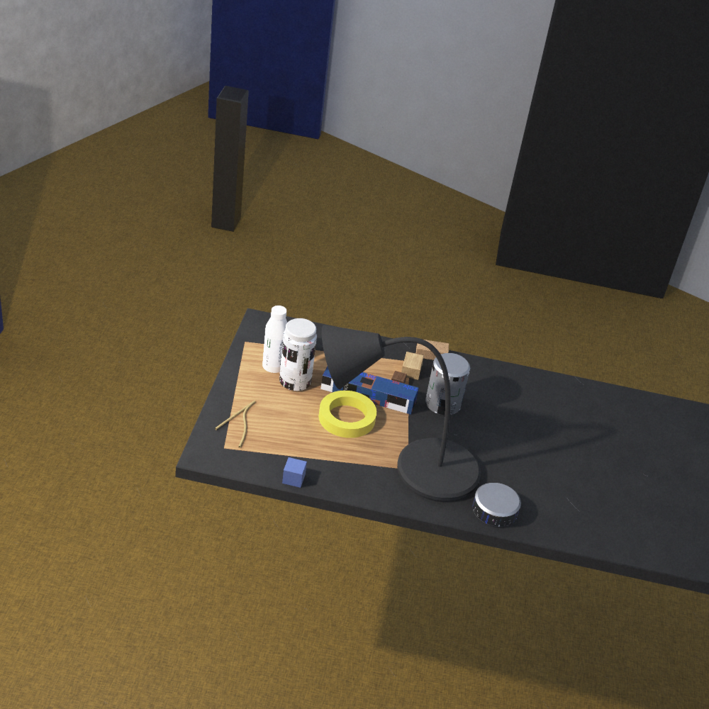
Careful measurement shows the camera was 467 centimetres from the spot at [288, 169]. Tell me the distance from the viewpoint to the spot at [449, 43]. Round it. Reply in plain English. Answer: The camera is separated from the spot at [449, 43] by 438 centimetres.
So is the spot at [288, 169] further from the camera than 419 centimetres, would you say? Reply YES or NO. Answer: YES
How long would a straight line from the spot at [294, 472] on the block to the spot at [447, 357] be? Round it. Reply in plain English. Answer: In the real scene, the spot at [294, 472] on the block and the spot at [447, 357] are separated by 41 centimetres, point to point.
